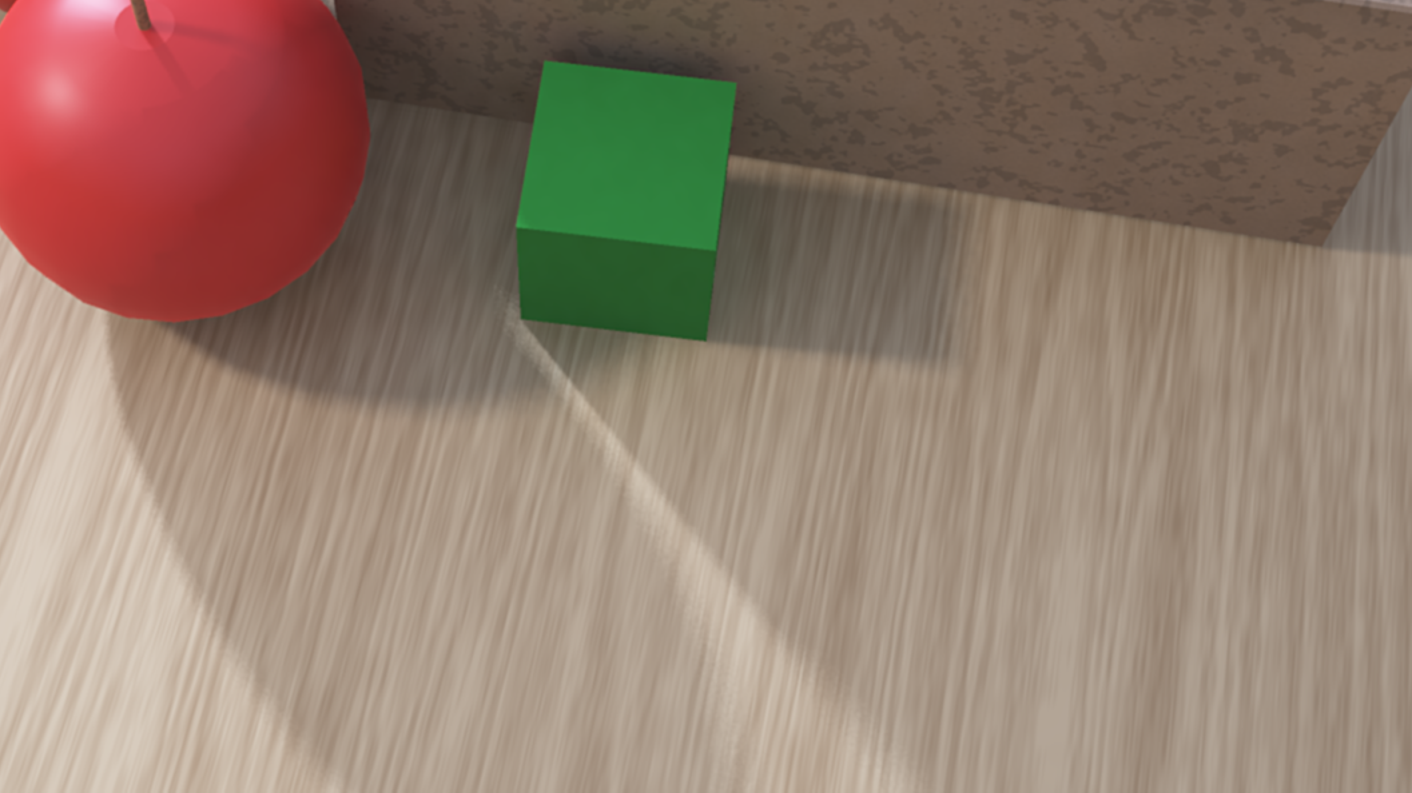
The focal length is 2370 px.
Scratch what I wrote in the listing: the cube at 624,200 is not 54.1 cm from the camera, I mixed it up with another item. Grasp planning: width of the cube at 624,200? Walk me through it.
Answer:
Distance from the camera: about 44.9 cm
Edges: (523, 188), (722, 212)
Size in pixels = sqrt((722 - 523)^2 + (212 - 188)^2) = 200 px
True size = distance from the camera * size in pixels / focal length = 44.9 * 200 / 2370 = 3.8 cm
